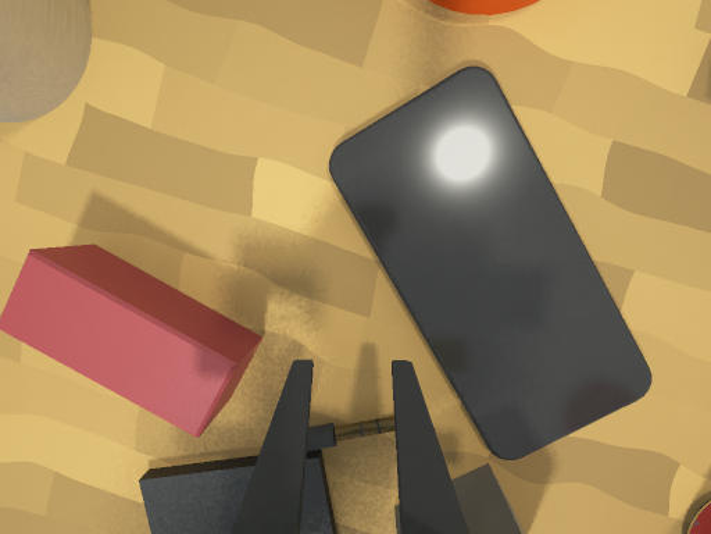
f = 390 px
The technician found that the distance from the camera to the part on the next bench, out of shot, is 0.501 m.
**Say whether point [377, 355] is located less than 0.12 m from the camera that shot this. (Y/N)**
N

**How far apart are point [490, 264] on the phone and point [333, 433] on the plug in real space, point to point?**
0.1 m

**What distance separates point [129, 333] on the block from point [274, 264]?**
0.061 m

